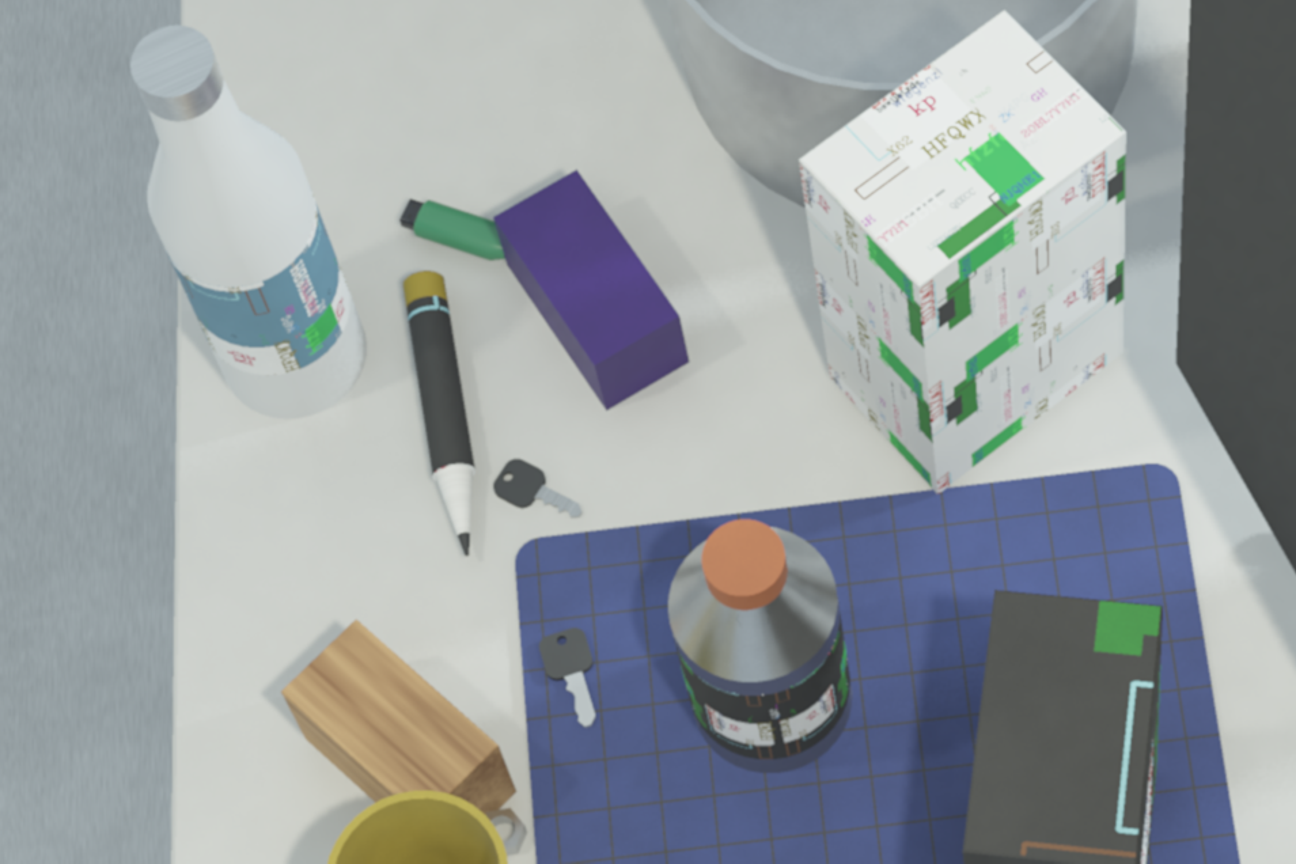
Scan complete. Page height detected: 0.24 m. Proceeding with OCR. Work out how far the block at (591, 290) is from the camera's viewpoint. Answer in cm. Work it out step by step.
Physical span ~ 9.1 cm
Edge pixels: (529, 197), (655, 382)
Apparent span = sqrt((655 - 529)**2 + (382 - 197)**2) = 224 px
Focal length ~ 3790 px
Distance from the camera = focal length * physical span / apparent span = 3790 * 9.1 / 224 = 154.0 cm
